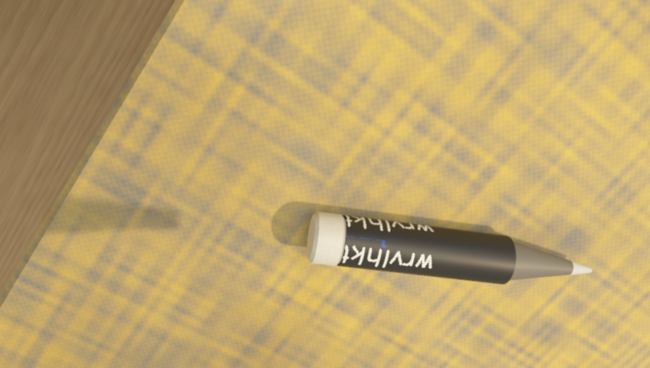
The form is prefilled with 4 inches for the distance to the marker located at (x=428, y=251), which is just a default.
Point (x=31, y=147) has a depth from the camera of 34.4 inches.
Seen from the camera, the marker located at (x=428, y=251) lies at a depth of 6.3 inches.
